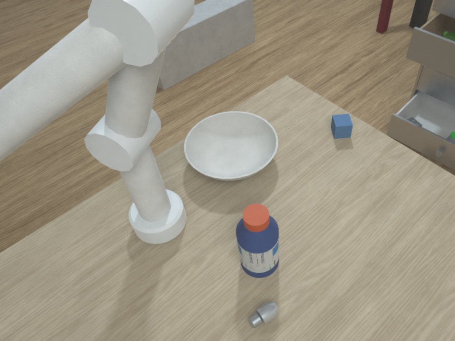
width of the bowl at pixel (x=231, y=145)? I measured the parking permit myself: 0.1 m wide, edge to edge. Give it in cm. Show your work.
Distance from the camera ~ 63.3 cm
Edges: (184, 146), (277, 146)
Span in the image = 277 - 184 = 93 px
Focal length ~ 410 px
Actual span = distance from the camera * span in the image / focal length = 63.3 * 93 / 410 = 14.4 cm
